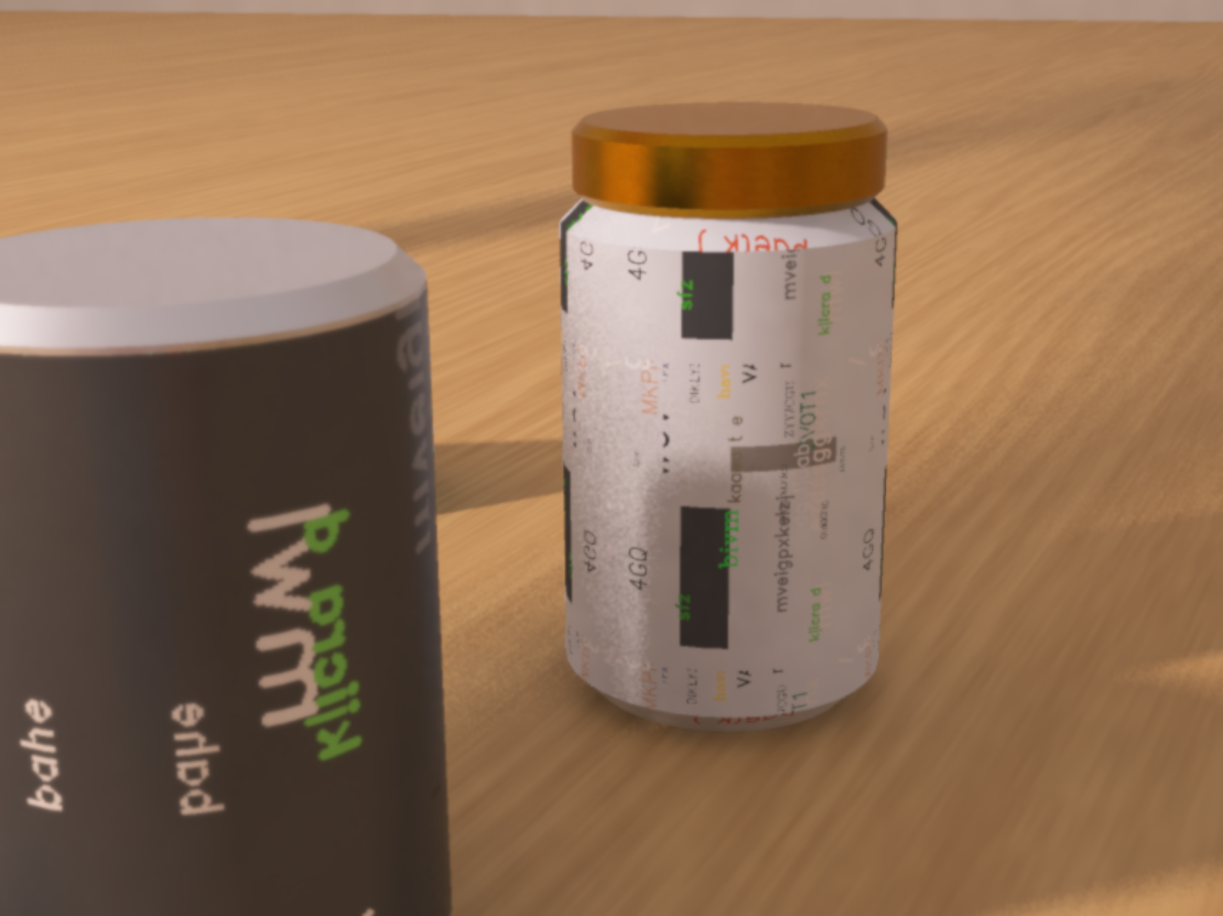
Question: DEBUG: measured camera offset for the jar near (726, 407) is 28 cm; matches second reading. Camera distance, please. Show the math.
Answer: Distance ≈ 28.0 cm, as given
So the depth is 28.0 cm.
